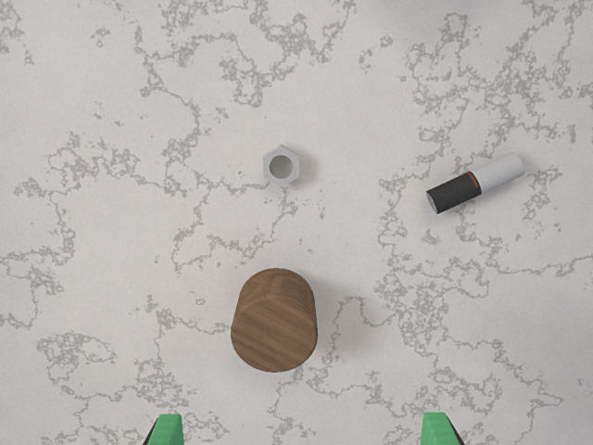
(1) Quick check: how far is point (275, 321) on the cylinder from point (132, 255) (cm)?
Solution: 9.6 cm
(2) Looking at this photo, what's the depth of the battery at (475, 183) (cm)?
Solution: 23.9 cm
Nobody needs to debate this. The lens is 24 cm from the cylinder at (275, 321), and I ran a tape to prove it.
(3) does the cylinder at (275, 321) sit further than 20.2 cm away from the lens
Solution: yes
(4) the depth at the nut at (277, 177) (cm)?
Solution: 24.9 cm
